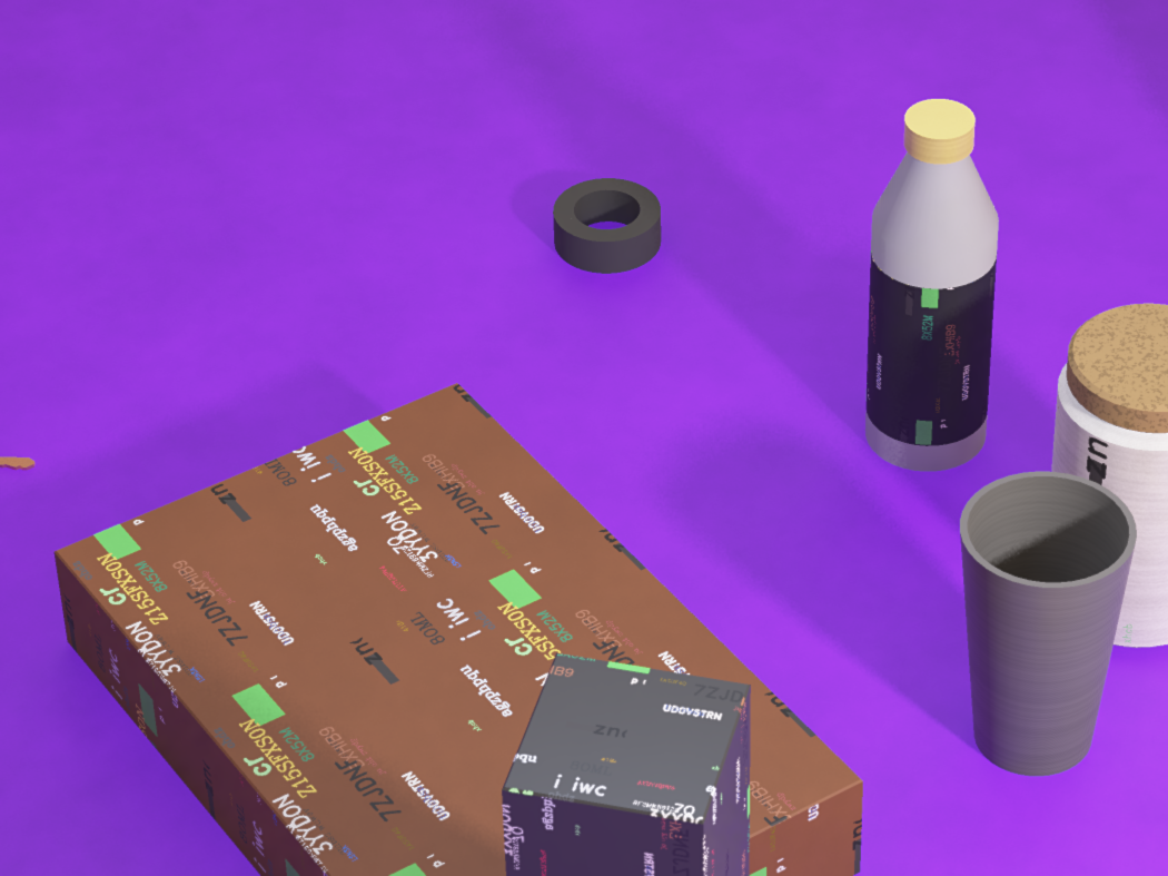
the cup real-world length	0.12 m
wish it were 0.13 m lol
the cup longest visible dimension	0.12 m
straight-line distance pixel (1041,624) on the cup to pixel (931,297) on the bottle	0.21 m
